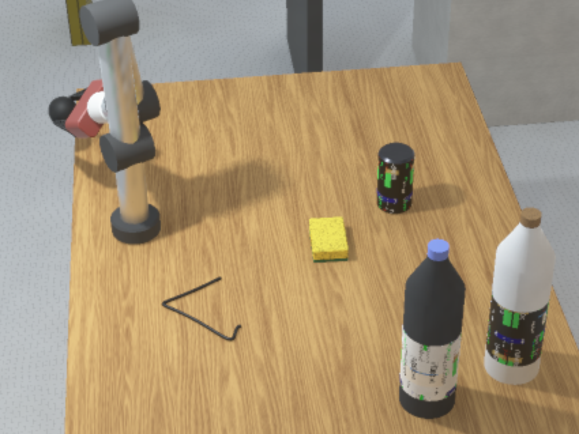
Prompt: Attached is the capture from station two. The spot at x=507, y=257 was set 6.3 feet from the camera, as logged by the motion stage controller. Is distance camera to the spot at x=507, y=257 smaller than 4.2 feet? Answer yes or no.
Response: no

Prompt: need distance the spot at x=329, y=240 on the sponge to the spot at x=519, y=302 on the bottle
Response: 1.5 feet

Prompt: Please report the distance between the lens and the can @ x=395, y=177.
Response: 7.7 feet

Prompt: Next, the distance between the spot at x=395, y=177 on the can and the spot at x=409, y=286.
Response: 1.6 feet

